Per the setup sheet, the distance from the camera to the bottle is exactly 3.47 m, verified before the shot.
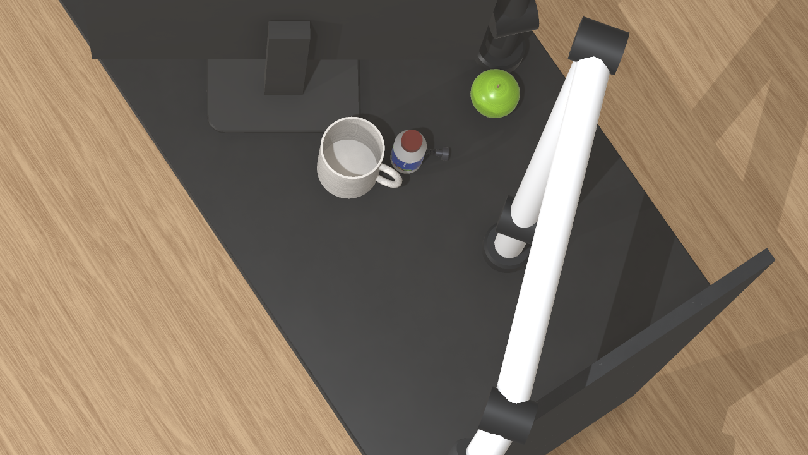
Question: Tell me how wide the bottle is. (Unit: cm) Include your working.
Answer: Depth ≈ 347.0 cm (your figure)
Edge pixels: (392, 146), (424, 156)
Apparent span = sqrt((424 - 392)^2 + (156 - 146)^2) = 34 px
Focal length ≈ 2460 px
Physical span = depth * apparent span / focal length = 347.0 * 34 / 2460 = 4.8 cm
